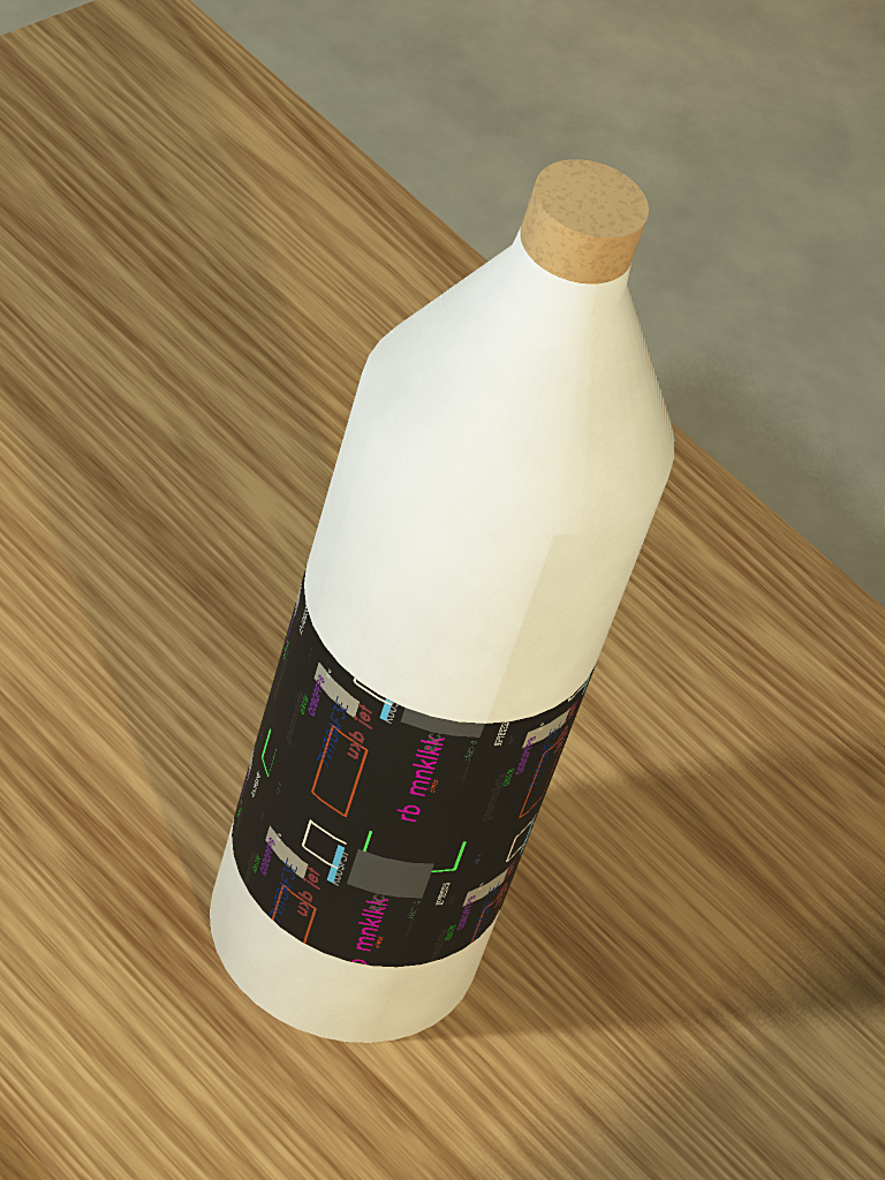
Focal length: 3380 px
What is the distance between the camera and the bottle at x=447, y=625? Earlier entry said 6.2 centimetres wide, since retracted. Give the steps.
Actual size ≈ 8.6 cm
Opposite edges: (310, 556), (604, 641)
Apparent size = √((604 − 310)² + (641 − 556)²) = 306 px
Depth = focal length × actual size ÷ apparent size = 3380 × 8.6 ÷ 306 = 95.0 cm
